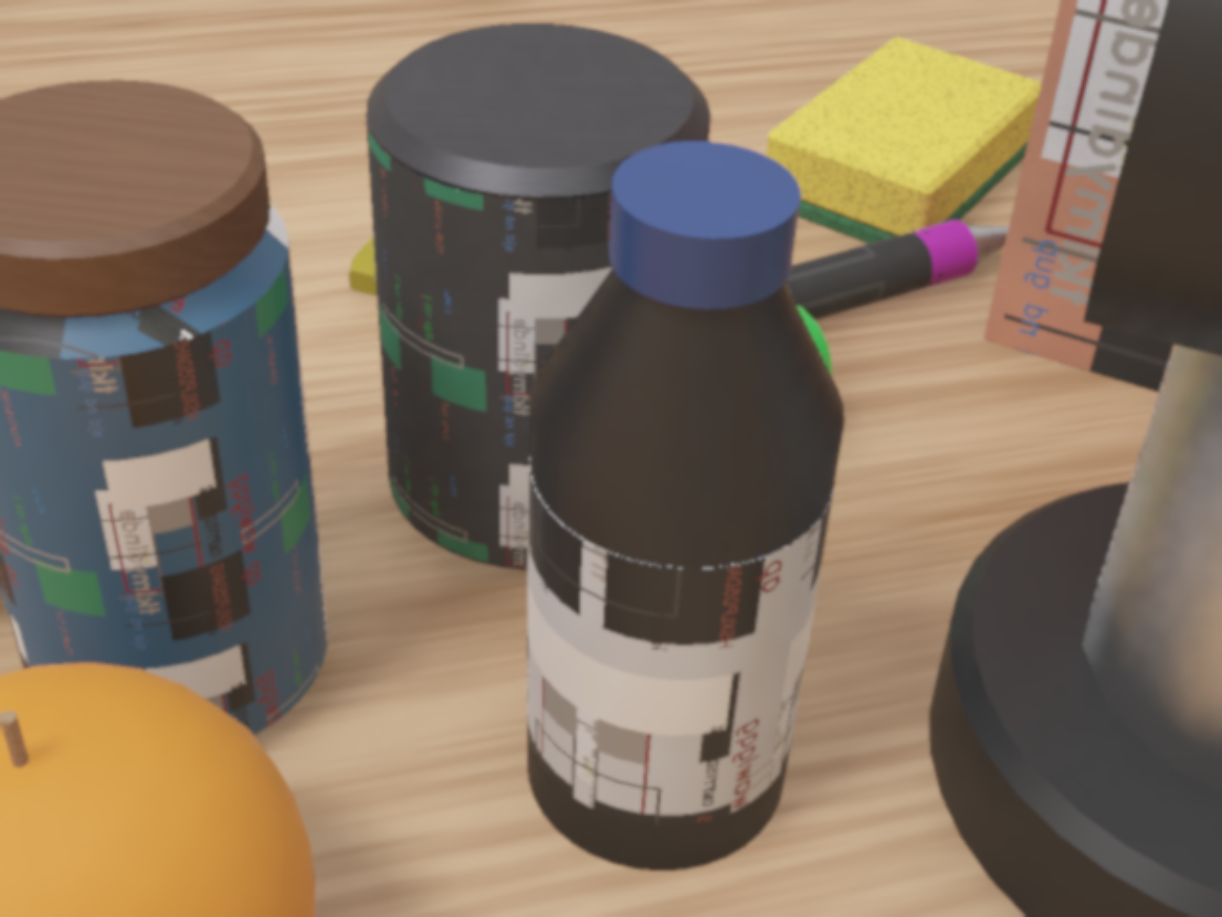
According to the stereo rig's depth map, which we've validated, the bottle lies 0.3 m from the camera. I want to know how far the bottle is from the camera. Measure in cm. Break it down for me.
Distance ≈ 30.0 cm, as given
No estimate is needed, so the answer is 30.0 cm.
